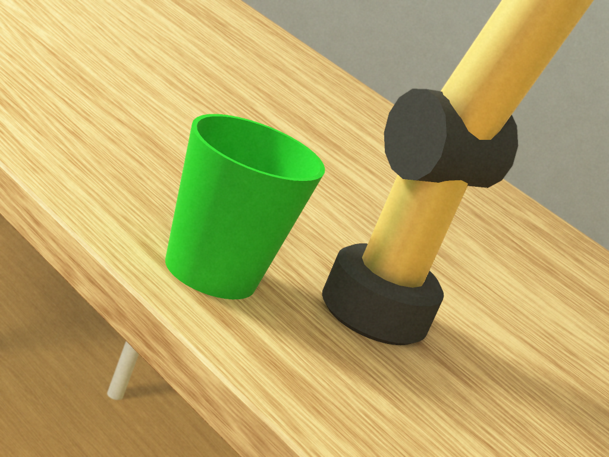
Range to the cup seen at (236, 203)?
30.1 in
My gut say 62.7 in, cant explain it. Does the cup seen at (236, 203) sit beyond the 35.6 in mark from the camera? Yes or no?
no
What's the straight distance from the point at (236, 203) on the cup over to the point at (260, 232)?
1 in
